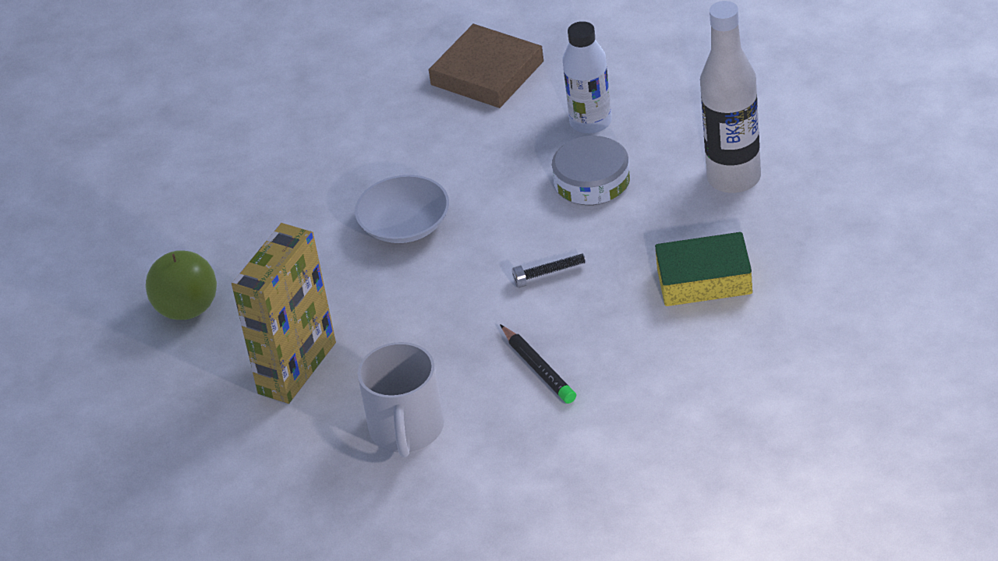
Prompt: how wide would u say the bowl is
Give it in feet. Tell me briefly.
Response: Around 0.3 ft, I'd say.

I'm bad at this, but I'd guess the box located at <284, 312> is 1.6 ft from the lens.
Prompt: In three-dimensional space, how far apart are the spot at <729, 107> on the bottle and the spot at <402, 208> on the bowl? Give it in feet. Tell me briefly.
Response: Looks like 1.3 ft.

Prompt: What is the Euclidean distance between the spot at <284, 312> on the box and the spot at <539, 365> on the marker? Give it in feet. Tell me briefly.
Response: About 0.9 ft.

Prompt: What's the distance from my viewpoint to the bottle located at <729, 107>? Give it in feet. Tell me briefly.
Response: Estimated at 9.5 ft.

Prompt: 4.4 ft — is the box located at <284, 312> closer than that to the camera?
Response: No

